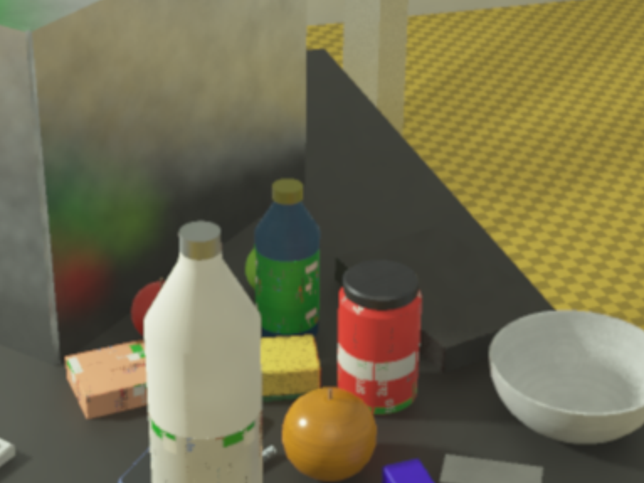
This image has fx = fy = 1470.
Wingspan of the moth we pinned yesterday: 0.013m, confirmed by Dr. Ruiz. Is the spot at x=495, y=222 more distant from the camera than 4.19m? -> no
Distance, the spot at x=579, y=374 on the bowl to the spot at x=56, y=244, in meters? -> 0.53m
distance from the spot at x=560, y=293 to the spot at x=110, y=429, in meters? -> 1.93m
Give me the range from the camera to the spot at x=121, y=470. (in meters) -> 1.34m
